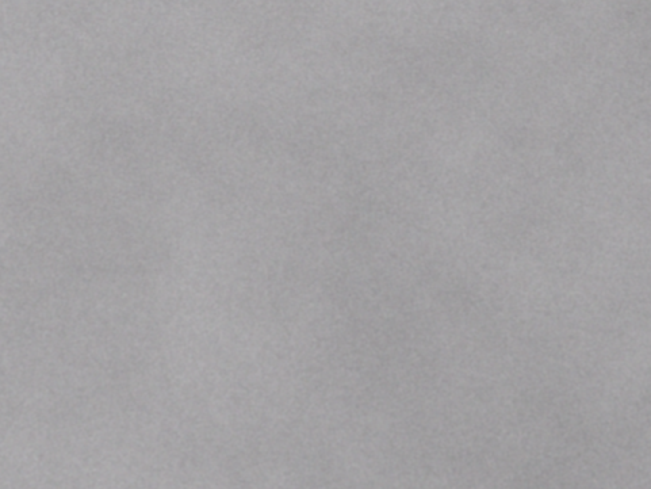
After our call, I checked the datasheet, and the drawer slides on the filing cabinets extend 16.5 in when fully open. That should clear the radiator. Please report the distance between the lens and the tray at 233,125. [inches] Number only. 19.4
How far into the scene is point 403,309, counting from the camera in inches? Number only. 18.7
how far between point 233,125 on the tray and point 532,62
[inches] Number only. 2.2
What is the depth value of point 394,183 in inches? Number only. 19.2
